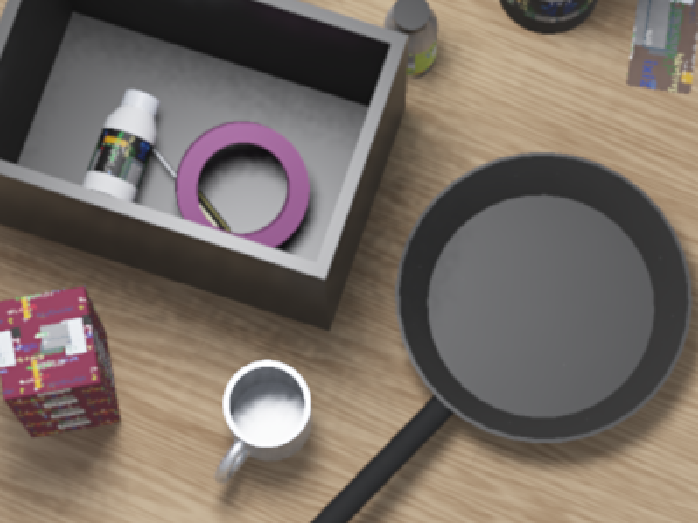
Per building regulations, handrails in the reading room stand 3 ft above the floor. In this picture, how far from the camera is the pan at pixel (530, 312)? 8.4 ft
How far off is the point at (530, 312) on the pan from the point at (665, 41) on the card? 0.8 ft
